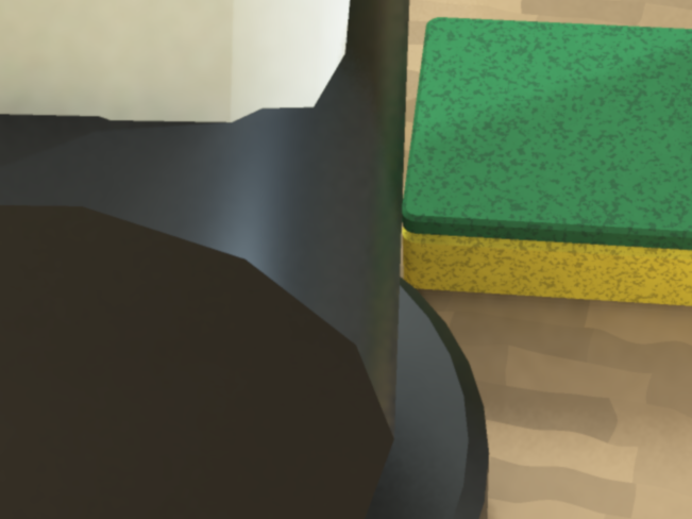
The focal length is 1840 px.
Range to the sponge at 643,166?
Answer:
40.6 cm
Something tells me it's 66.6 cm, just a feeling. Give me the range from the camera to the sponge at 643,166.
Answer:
40.6 cm
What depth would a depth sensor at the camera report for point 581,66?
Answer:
42.8 cm
